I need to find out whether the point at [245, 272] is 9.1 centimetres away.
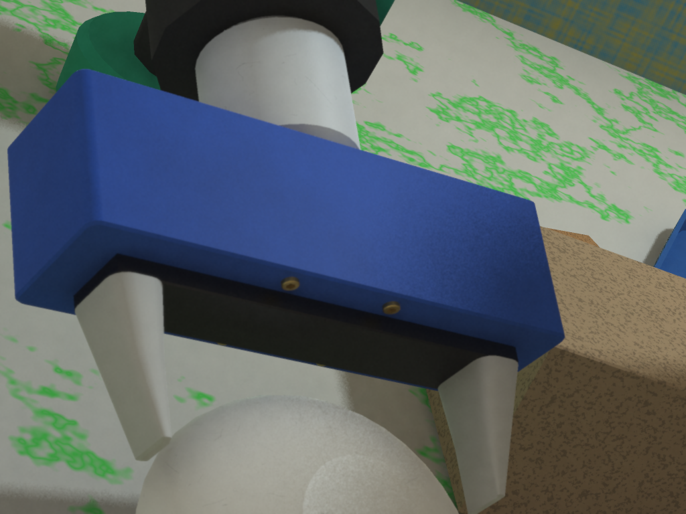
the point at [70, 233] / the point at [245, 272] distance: 4.9 centimetres
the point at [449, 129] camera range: 100.7 centimetres
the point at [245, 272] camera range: 47.2 centimetres
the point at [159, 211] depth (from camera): 45.5 centimetres
